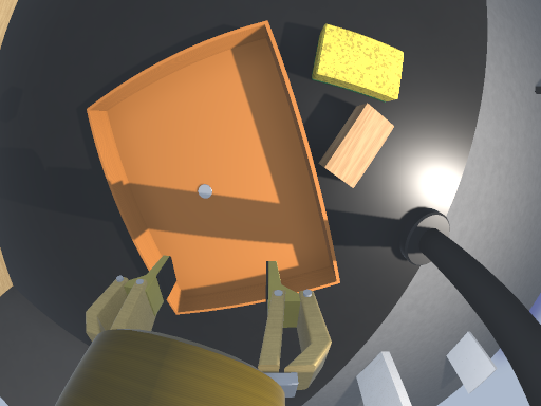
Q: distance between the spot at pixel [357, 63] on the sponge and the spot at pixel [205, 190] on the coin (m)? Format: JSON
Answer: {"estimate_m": 0.233}
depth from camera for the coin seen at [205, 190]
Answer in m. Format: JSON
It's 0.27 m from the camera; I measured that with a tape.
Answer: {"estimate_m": 0.27}
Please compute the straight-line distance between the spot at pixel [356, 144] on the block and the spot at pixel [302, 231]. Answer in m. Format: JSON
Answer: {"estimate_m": 0.127}
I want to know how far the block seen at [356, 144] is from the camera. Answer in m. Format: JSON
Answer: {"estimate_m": 0.222}
